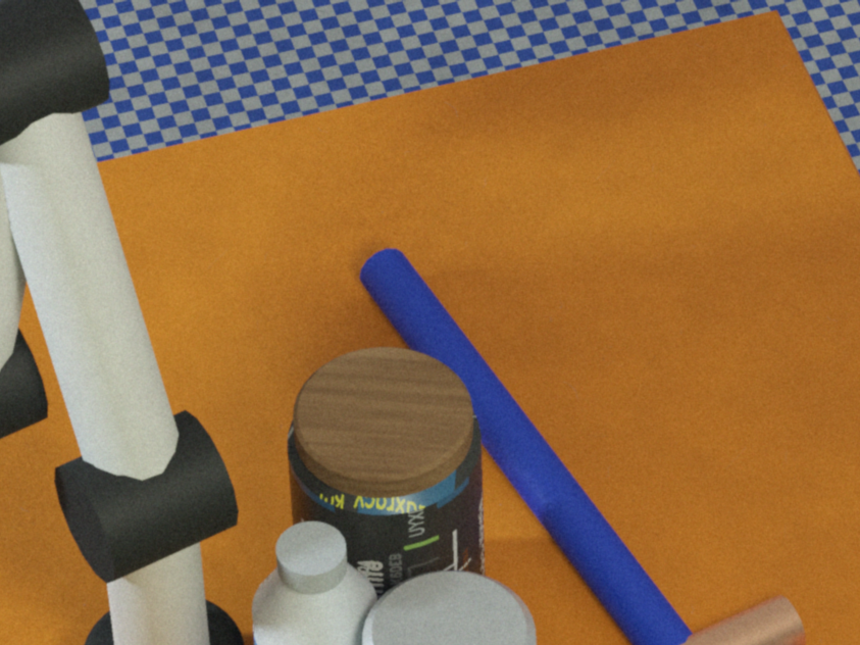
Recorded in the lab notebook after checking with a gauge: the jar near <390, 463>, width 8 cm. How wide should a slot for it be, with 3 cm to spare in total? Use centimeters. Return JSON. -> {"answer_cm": 11}
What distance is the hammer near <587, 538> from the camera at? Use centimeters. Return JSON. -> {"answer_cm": 202}
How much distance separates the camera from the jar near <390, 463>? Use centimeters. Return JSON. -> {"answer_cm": 190}
